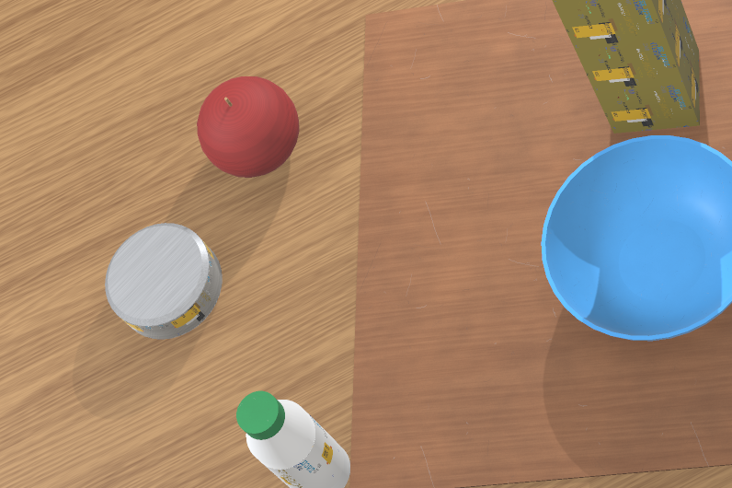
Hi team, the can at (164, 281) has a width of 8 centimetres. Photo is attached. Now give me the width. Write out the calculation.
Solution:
Actual span: about 8.0 cm (your figure)
So the width is 8.0 cm.
